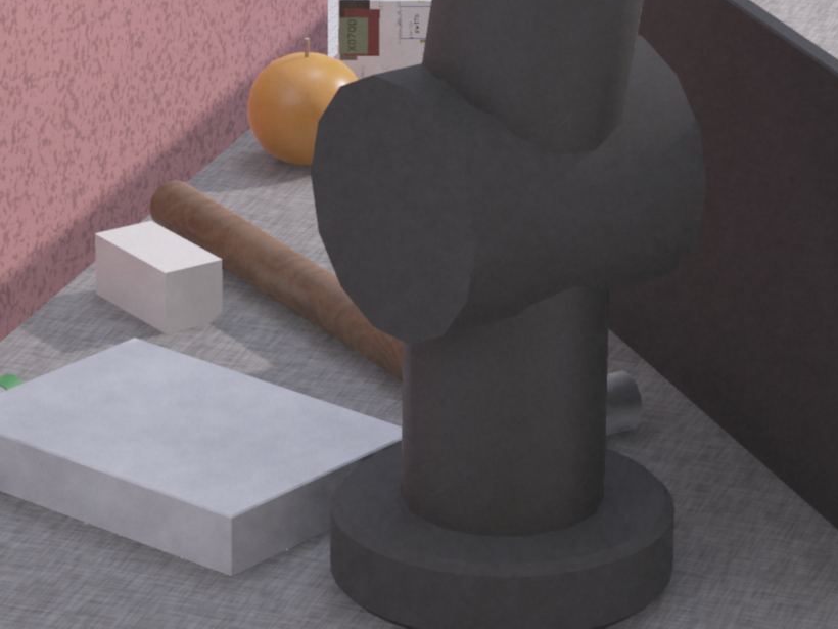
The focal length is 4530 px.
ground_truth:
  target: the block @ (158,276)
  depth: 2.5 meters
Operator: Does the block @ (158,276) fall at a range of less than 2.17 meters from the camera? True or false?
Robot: false
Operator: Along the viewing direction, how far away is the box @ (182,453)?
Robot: The camera is 2.27 meters from the box @ (182,453).
